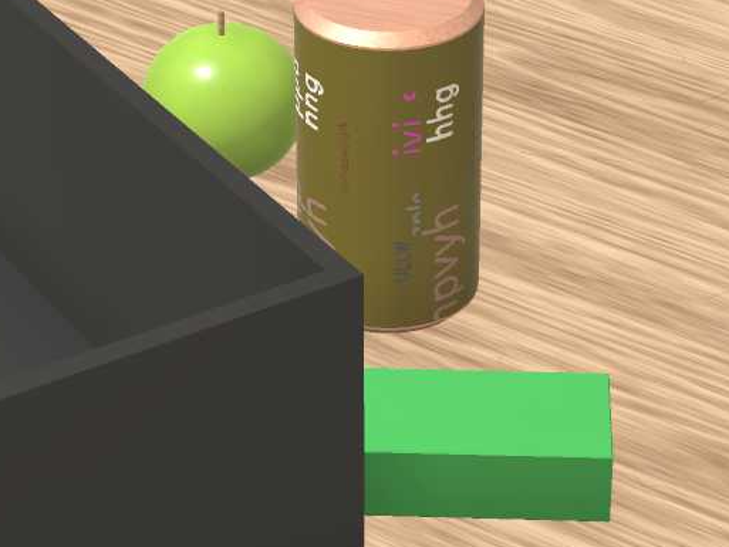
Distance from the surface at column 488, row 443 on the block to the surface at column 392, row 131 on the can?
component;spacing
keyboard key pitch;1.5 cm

12.1 cm

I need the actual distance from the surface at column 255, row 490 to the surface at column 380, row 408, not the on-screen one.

9.8 cm

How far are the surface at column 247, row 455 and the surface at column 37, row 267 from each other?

22 cm

